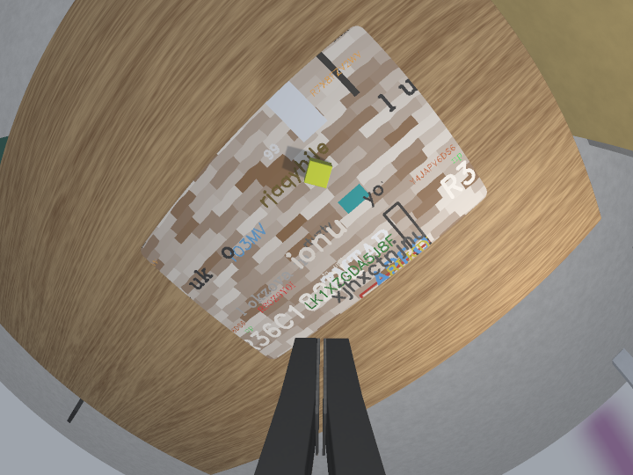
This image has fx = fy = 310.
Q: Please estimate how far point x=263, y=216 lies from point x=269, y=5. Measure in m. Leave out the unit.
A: 0.246
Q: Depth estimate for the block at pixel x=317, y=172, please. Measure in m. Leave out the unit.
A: 0.314
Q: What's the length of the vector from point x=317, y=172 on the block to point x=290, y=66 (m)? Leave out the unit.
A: 0.121
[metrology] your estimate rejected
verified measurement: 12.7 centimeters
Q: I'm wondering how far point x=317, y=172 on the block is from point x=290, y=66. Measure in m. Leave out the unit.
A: 0.127
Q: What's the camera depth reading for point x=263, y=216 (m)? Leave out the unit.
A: 0.376
